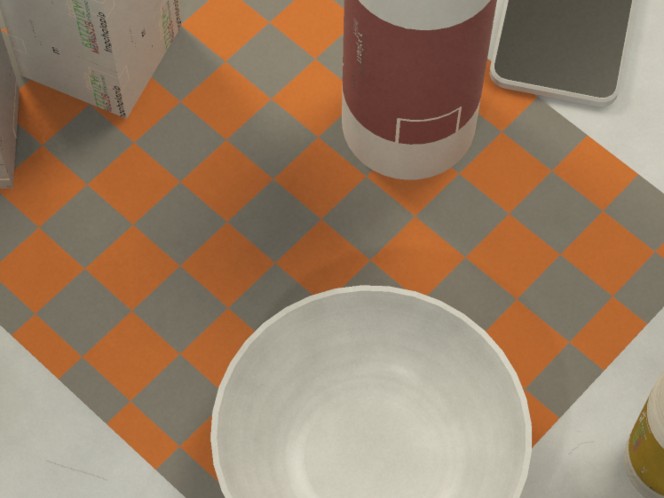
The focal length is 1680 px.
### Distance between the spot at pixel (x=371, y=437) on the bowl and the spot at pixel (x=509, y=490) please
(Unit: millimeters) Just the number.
84

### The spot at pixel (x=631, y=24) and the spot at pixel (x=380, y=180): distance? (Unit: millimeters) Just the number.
180

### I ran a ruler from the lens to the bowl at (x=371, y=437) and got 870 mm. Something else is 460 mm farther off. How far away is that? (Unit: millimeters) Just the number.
1330

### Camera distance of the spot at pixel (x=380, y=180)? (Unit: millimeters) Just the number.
941

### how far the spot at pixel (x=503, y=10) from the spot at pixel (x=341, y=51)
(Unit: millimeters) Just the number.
98

